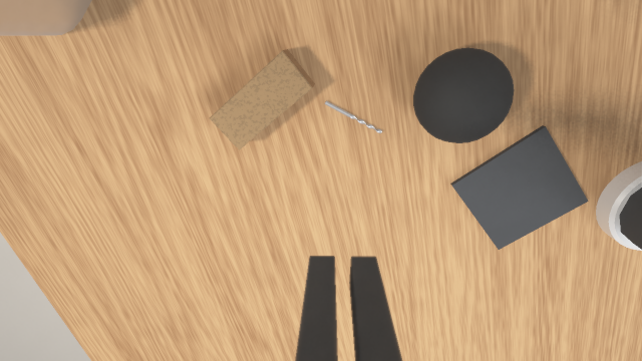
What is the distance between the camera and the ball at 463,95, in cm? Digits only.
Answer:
22
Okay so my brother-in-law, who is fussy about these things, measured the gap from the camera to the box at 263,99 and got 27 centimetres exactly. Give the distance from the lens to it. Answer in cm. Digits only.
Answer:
27
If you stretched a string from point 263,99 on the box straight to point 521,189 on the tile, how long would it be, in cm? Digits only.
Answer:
25
